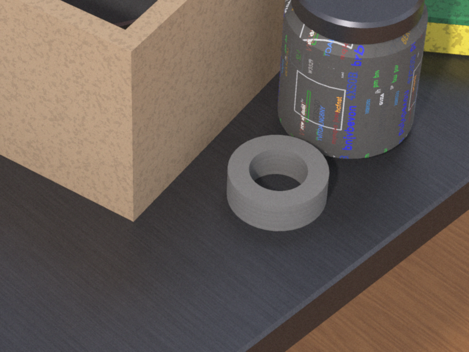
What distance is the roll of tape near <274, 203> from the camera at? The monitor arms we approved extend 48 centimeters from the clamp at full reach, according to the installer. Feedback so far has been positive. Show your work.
Actual size ~ 5.4 cm
Edges: (227, 178), (327, 188)
Apparent size = sqrt((327 - 227)**2 + (188 - 178)**2) = 100 px
Focal length ~ 1710 px
Depth = focal length * actual size / apparent size = 1710 * 5.4 / 100 = 92.3 cm
